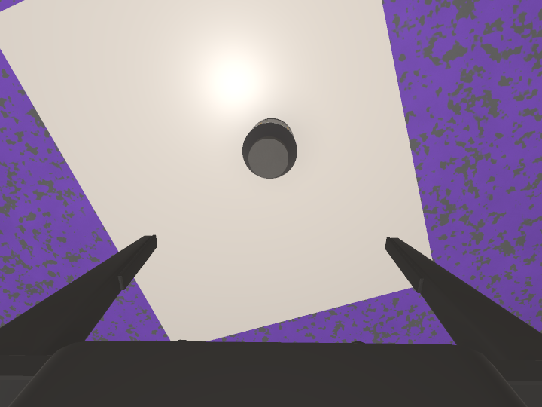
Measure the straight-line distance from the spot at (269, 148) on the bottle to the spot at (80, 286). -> I'd say 15.2cm.
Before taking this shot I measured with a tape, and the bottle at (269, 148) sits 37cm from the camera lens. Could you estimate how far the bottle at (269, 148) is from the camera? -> The answer is 37cm.
